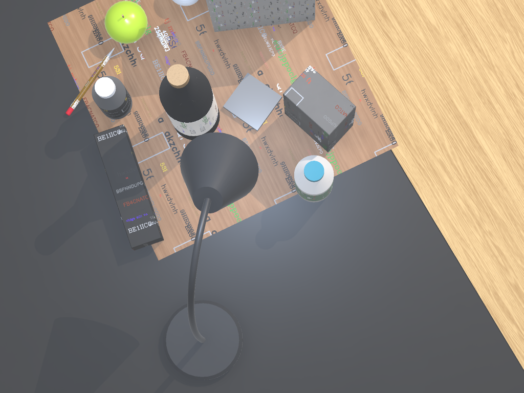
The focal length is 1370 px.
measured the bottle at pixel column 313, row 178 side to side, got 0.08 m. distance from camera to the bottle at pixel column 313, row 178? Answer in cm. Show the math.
True size = 8.0 cm, as given
Endpoints: (294, 178), (333, 178)
Apparent size = 333 - 294 = 39 px
Depth = focal length * true size / apparent size = 1370 * 8.0 / 39 = 281.0 cm
